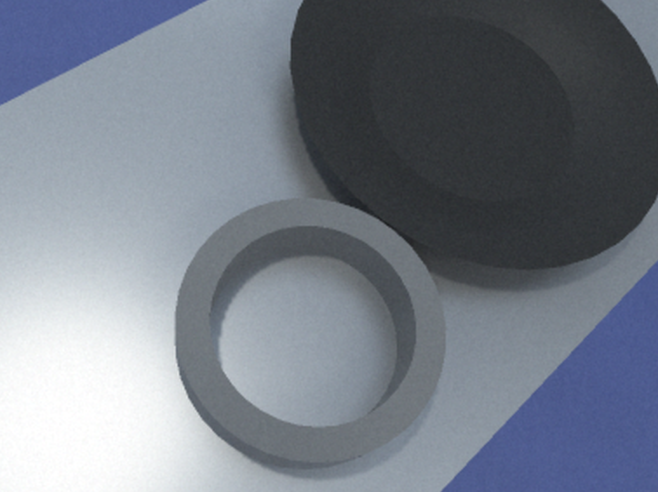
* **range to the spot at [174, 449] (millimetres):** 235
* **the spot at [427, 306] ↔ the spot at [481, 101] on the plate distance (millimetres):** 123
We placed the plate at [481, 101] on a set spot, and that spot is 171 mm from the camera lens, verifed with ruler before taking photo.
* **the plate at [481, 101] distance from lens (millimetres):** 171
